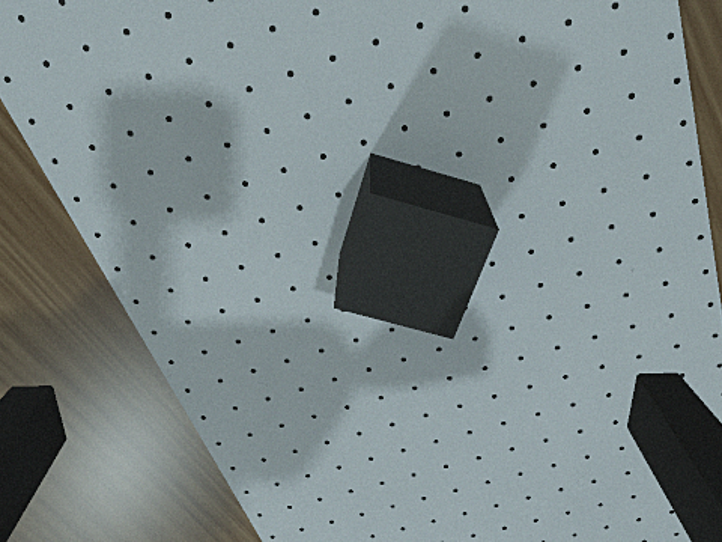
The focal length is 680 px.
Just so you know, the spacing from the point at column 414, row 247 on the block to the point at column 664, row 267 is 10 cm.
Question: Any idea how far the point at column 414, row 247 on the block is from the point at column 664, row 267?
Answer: 10 cm

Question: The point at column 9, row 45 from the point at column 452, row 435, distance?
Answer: 20.5 cm

